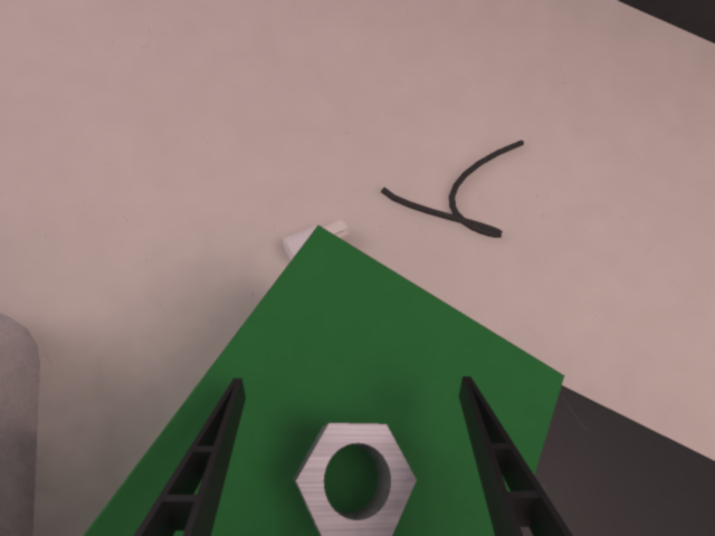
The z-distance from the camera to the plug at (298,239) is 26.8 cm.
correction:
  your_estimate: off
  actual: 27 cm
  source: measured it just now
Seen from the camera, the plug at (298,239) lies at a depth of 27 cm.
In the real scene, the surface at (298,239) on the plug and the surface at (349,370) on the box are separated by 13.3 cm, point to point.
